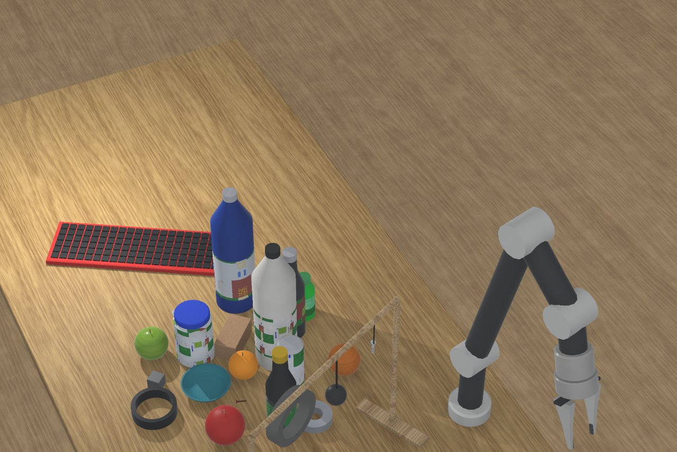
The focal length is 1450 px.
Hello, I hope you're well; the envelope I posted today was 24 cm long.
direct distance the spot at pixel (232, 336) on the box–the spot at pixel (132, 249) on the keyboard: 38 cm
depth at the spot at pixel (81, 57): 510 cm
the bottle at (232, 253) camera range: 300 cm
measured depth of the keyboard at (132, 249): 325 cm
